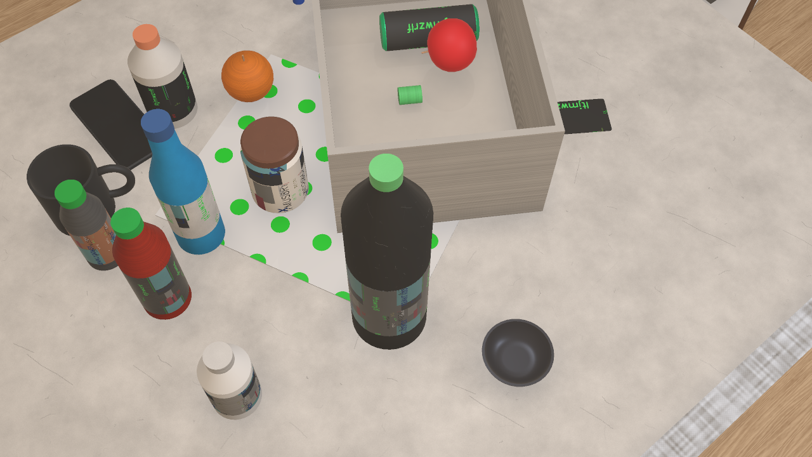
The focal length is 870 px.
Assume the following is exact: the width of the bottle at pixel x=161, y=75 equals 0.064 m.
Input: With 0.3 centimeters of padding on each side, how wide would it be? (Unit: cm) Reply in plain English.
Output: That would be 7 centimeters.
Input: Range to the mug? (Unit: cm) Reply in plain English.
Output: It's 107.4 centimeters away.
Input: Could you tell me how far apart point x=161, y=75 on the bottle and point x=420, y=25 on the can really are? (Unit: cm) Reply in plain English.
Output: I get 35.1 centimeters.
